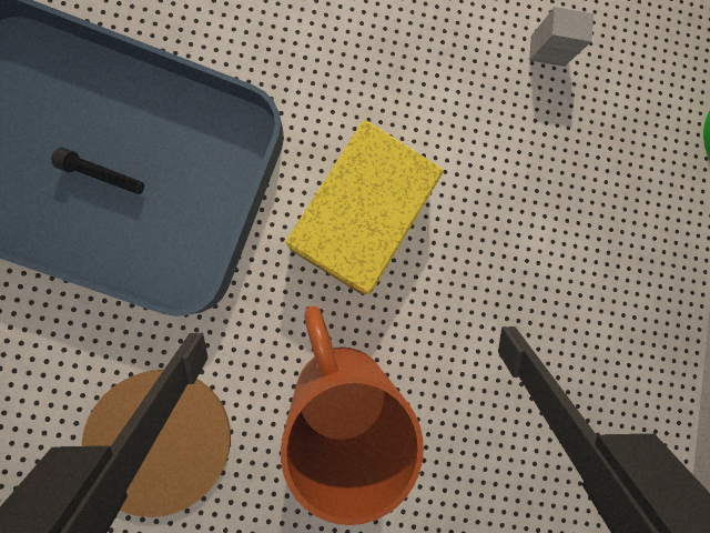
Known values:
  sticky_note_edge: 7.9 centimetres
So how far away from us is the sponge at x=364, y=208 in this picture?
26 centimetres
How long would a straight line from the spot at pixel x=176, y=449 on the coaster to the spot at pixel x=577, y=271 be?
34 centimetres
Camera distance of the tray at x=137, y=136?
29 centimetres
